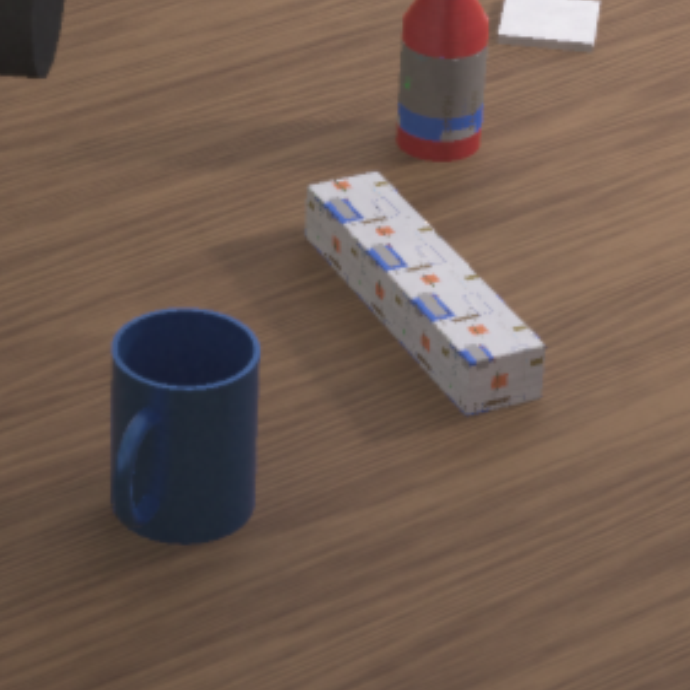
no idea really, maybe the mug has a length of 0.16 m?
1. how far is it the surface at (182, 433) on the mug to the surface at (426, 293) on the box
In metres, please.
around 0.24 m
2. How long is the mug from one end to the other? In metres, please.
around 0.12 m
